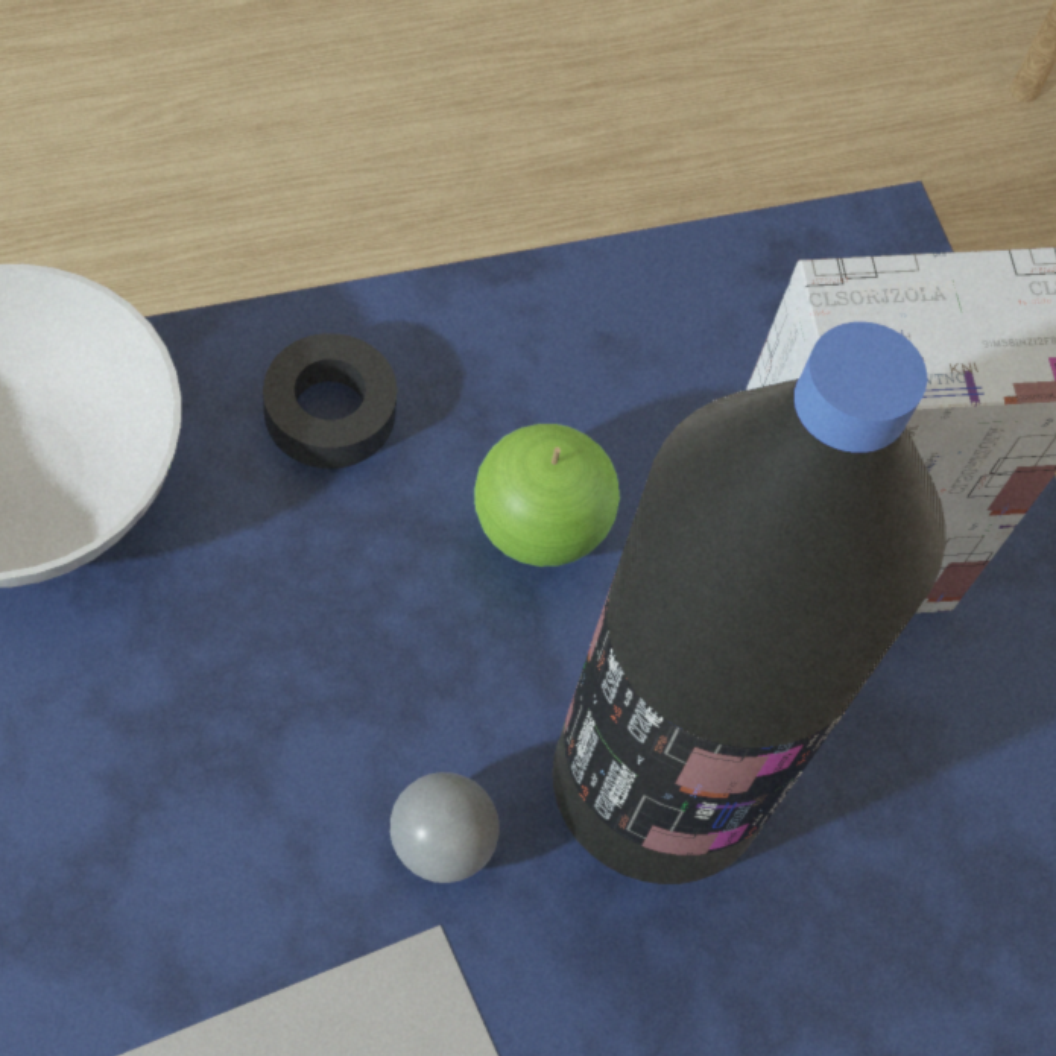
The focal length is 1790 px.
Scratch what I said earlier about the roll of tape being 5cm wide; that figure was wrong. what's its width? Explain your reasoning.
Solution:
Depth ≈ 79.4 cm
Edge pixels: (263, 401), (395, 401)
Size in the image = 395 − 263 = 132 px
Physical size = depth × size in the image ÷ focal length = 79.4 × 132 ÷ 1790 = 5.9 cm
